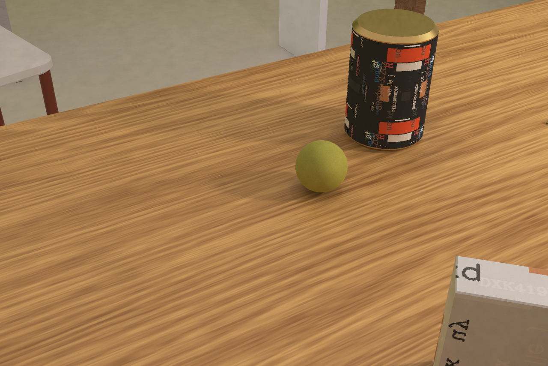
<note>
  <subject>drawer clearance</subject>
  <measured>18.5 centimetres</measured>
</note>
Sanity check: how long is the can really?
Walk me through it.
Distance from the camera ≈ 59.0 cm
Endpoints: (385, 150), (396, 9)
Apparent size = √((396 − 385)² + (150 − 9)²) = 141 px
Focal length ≈ 660 px
True size = distance from the camera × apparent size ÷ focal length = 59.0 × 141 ÷ 660 = 12.6 cm
